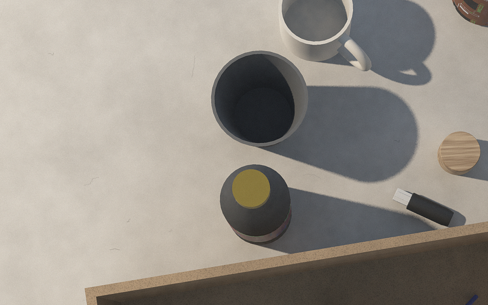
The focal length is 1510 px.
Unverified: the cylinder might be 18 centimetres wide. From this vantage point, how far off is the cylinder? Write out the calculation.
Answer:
Physical size ≈ 4.2 cm
Opposite edges: (443, 169), (473, 136)
Apparent size = sqrt((473 - 443)^2 + (169 - 136)^2) = 45 px
Distance = focal length * physical size / apparent size = 1510 * 4.2 / 45 = 140.9 cm
